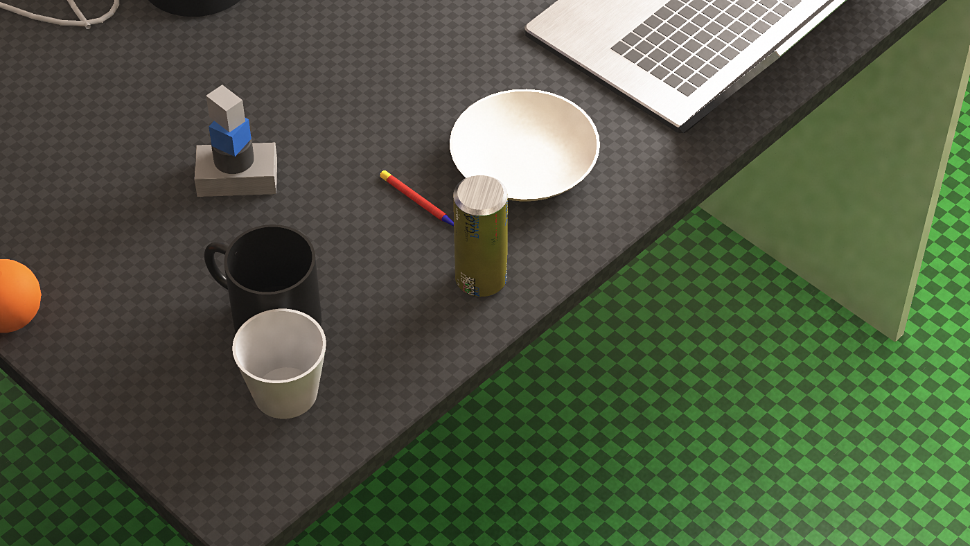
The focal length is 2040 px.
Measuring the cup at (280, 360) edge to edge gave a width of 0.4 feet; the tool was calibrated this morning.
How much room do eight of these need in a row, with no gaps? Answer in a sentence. That would be 3.2 feet.
